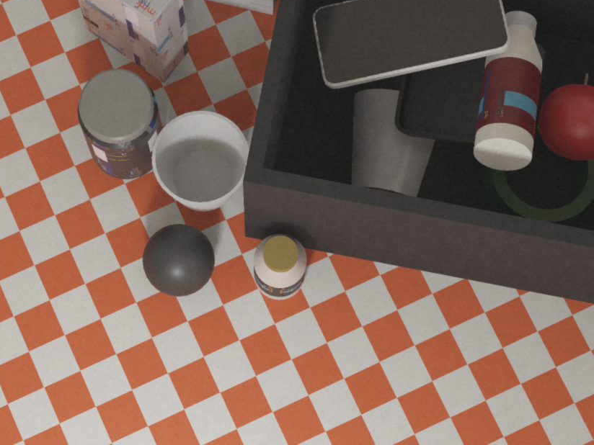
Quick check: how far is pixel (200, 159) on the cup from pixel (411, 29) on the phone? 0.9 ft
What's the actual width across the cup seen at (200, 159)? 0.3 ft
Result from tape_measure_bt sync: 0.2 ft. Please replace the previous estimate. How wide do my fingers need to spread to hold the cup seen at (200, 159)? 0.2 ft
